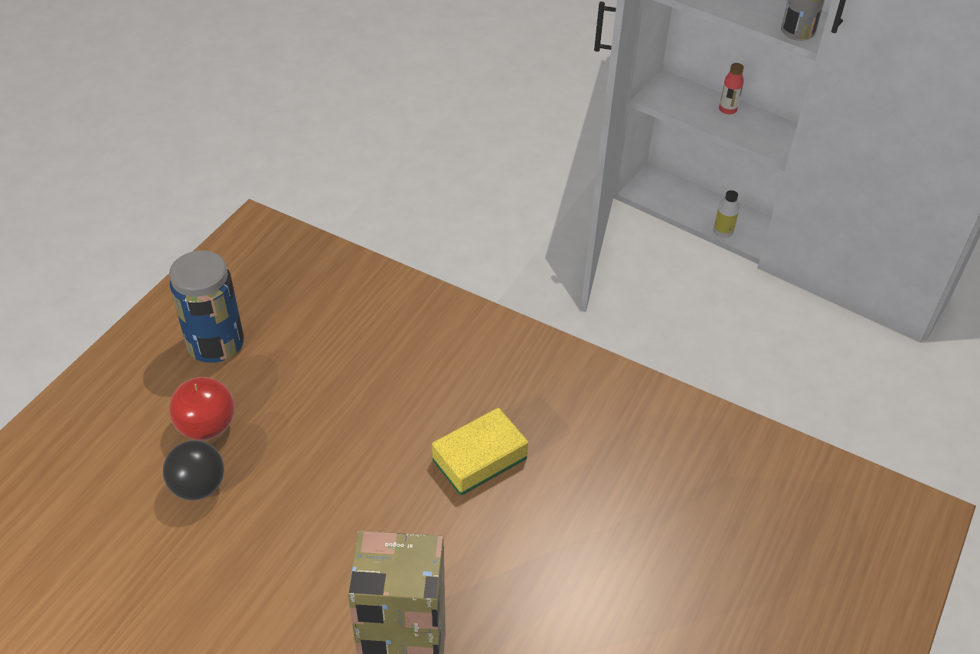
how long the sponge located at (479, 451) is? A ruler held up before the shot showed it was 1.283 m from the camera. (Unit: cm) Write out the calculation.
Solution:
Distance ≈ 128.3 cm (from the question)
Opposite edges: (441, 471), (518, 429)
Size in the image = √((518 - 441)² + (471 - 429)²) = 88 px
Focal length ≈ 1120 px
True size = distance · size in the image / focal length = 128.3 · 88 / 1120 = 10.1 cm
